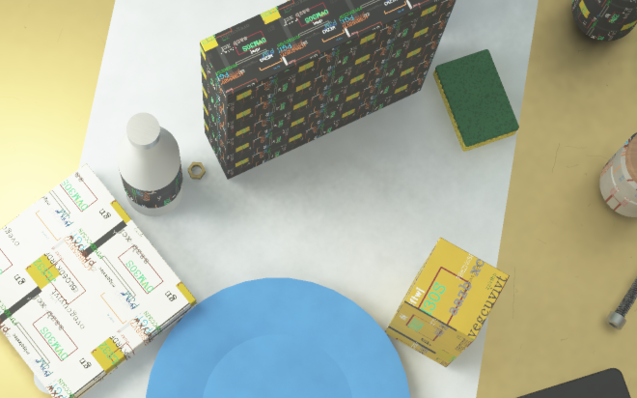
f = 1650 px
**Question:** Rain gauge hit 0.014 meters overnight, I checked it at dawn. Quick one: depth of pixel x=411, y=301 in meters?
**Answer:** about 1.47 meters

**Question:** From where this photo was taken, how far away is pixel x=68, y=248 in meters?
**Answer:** about 1.63 meters

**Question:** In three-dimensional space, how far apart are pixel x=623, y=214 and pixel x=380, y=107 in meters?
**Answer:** about 0.27 meters

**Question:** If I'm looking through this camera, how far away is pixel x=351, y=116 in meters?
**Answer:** about 1.69 meters

